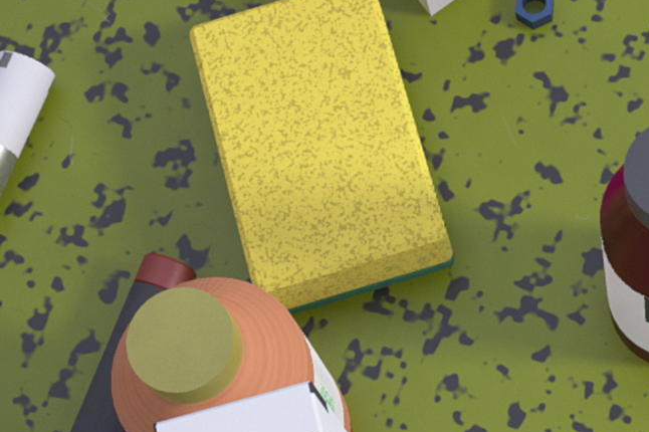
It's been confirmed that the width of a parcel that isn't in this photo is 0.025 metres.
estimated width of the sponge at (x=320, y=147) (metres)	0.06
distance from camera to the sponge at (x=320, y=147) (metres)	0.65
